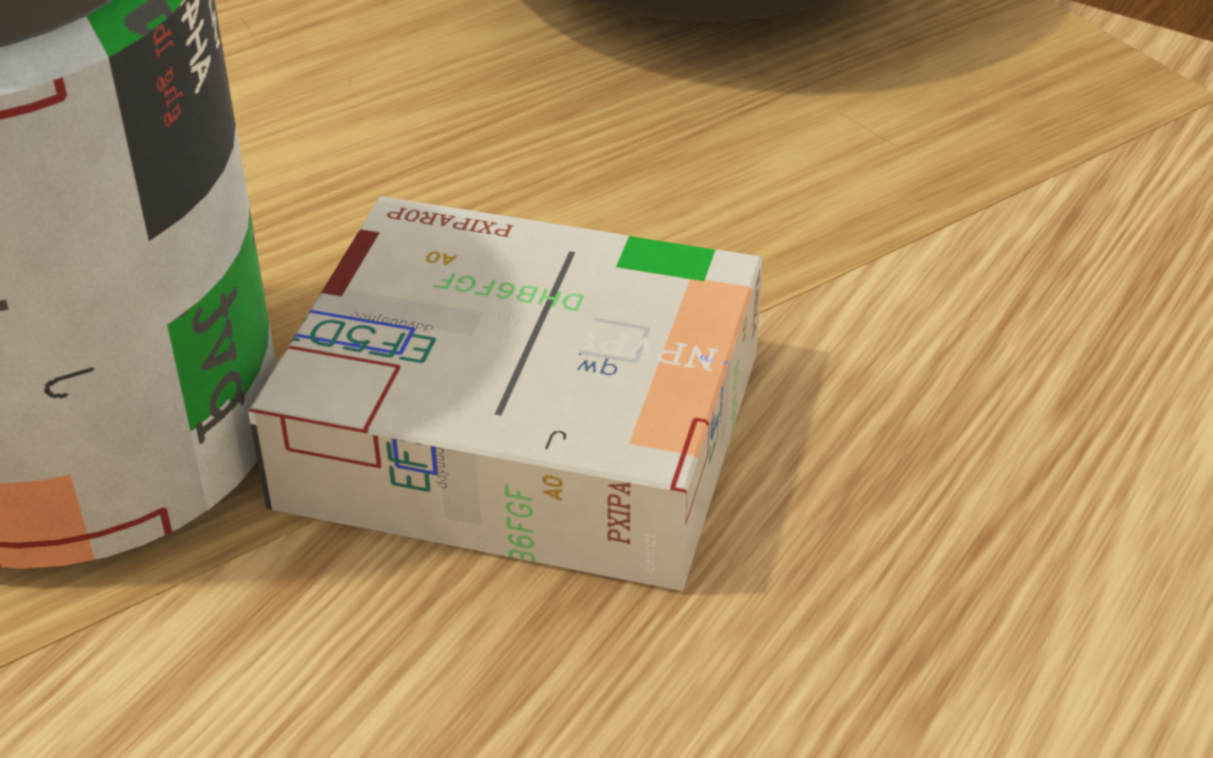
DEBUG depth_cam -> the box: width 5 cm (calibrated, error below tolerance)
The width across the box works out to 5 cm.
